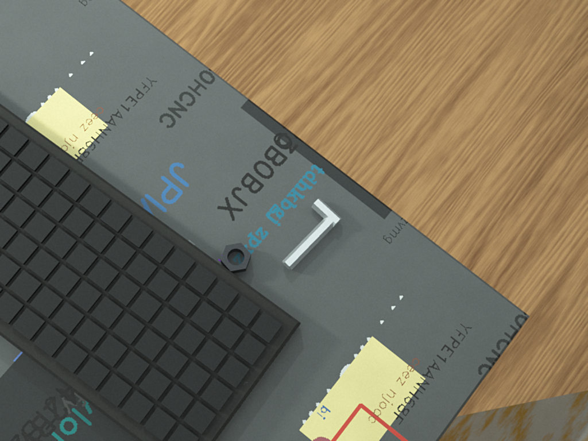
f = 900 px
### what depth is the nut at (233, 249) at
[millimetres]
647mm

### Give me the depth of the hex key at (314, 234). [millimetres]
653mm

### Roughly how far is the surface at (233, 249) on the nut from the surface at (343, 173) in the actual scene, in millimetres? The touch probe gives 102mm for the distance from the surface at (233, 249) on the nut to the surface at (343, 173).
102mm

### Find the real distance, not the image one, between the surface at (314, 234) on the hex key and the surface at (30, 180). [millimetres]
208mm

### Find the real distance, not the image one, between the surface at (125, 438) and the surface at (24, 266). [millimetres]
139mm

